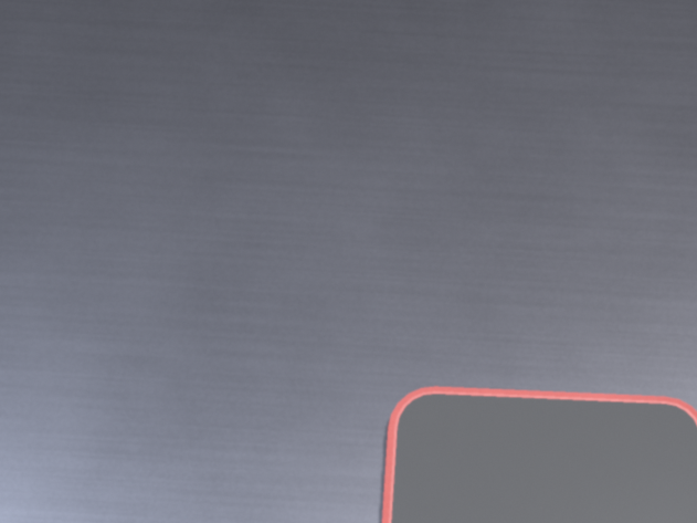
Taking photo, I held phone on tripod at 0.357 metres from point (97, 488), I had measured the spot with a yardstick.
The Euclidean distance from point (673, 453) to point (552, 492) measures 0.022 metres.
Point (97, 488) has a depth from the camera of 0.357 metres.
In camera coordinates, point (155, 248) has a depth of 0.371 metres.
